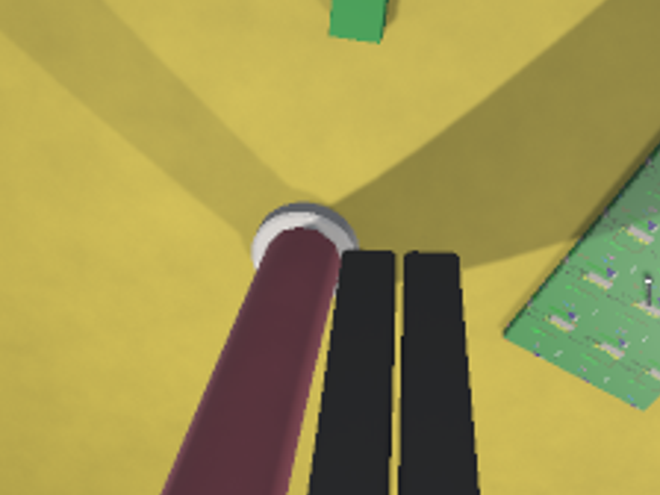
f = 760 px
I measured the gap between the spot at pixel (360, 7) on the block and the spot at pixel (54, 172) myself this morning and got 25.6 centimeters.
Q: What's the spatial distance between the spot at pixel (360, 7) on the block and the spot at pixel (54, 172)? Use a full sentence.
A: The vector from the spot at pixel (360, 7) on the block to the spot at pixel (54, 172) has a length of 25.6 centimeters.
